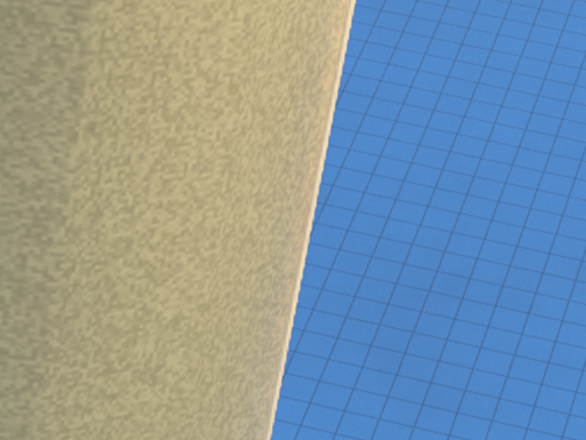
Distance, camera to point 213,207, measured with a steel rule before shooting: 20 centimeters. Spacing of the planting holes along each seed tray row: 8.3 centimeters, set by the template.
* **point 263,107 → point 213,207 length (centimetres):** 0.8
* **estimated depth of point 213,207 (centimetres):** 20
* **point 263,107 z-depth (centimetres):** 19.9
